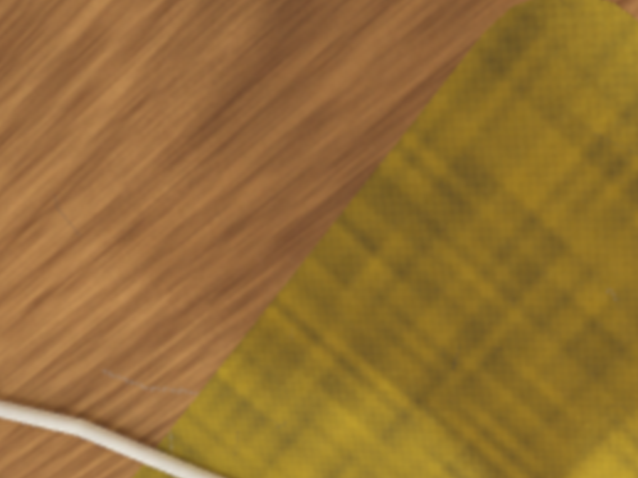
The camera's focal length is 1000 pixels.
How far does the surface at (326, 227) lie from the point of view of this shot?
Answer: 18.6 centimetres.
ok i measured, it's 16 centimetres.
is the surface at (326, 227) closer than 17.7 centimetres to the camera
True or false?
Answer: True.
